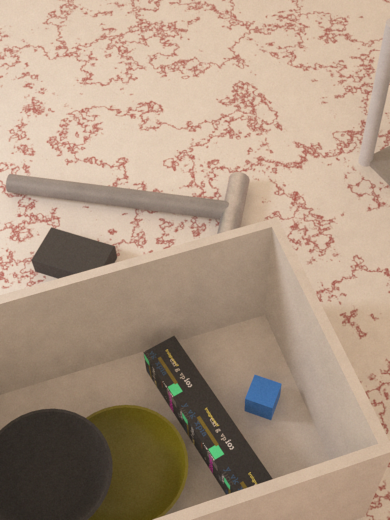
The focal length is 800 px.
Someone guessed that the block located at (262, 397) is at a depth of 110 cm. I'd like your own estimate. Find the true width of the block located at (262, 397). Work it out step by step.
Distance ≈ 84.0 cm
Endpoints: (247, 392), (277, 402)
Apparent size = √((277 - 247)² + (402 - 392)²) = 32 px
Real size = distance × apparent size / focal length = 84.0 × 32 / 800 = 3.4 cm
